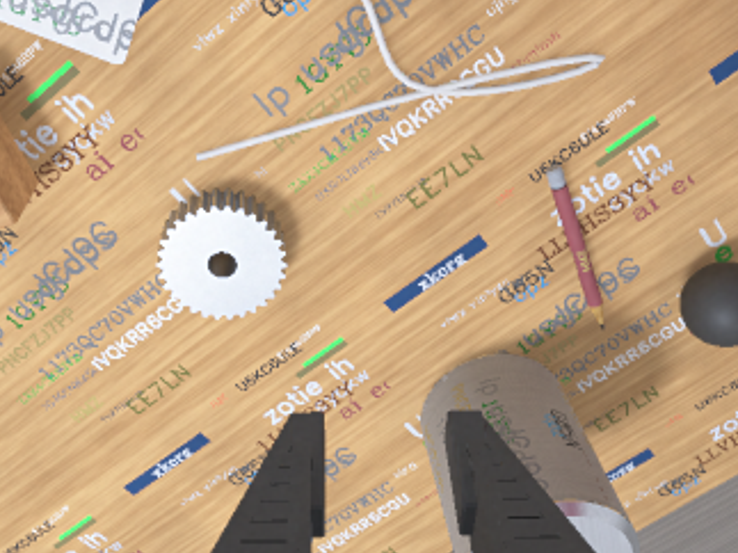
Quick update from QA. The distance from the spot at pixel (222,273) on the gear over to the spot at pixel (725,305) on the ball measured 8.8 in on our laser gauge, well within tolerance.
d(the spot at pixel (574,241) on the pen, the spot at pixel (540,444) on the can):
3.7 in
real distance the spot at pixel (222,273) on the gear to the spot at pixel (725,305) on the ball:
8.8 in
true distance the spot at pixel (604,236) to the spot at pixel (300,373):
6.3 in
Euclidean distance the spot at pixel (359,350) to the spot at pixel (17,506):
7.9 in
